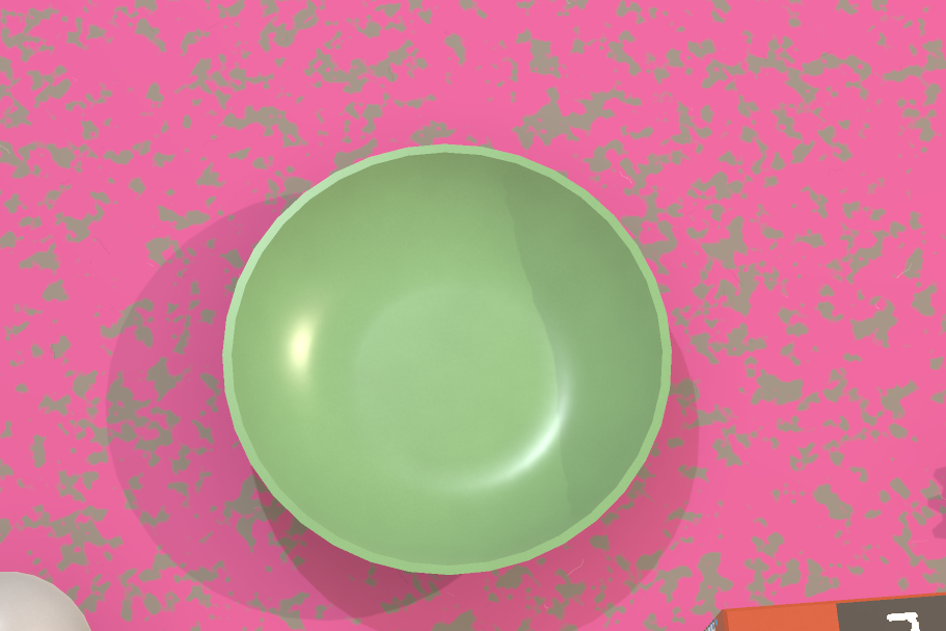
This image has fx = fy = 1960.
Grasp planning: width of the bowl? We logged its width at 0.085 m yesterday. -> 0.085 m
